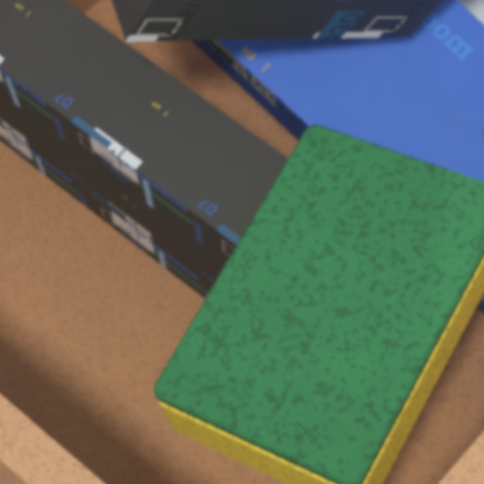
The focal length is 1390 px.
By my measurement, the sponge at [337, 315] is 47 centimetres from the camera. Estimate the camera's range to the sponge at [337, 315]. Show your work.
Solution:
Distance from the camera = 47.0 cm, as given
There's nothing to calculate: the depth is 47.0 cm.
